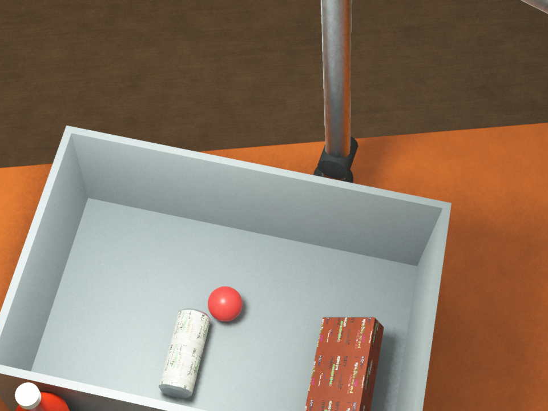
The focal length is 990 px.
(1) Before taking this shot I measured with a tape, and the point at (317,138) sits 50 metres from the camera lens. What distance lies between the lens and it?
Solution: About 2.52 metres, going by the photo. Is 50 metres a typo?
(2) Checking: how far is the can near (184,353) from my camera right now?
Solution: Roughly 1.54 metres.
